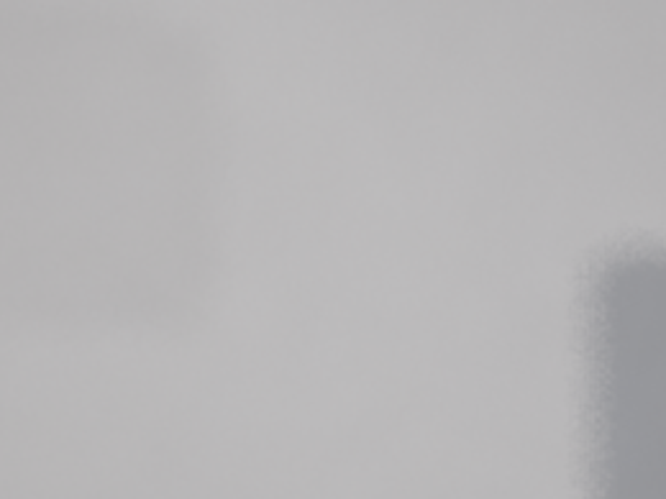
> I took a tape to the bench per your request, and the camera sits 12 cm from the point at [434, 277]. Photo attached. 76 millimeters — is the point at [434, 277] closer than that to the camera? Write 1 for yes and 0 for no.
0
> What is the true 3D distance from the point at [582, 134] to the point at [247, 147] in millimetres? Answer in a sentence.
It comes to 41 millimeters.
